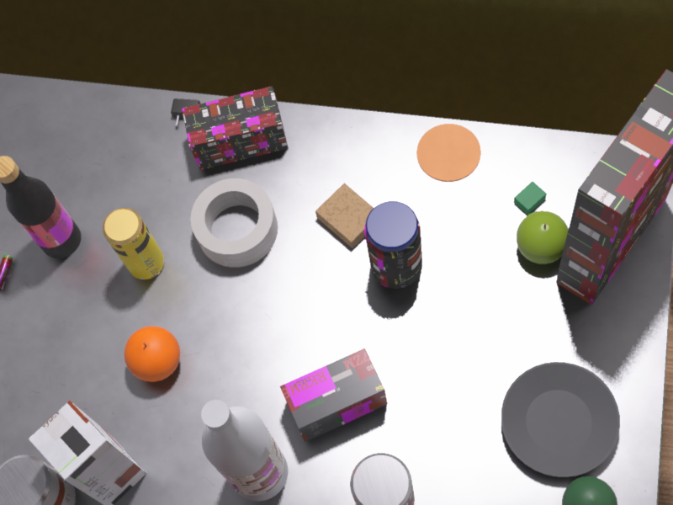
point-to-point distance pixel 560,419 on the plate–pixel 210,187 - 0.57 metres
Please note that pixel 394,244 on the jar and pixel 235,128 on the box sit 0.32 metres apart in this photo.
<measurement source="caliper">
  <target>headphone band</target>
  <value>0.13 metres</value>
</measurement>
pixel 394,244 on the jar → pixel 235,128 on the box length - 0.32 metres
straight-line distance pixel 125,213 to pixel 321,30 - 0.47 metres
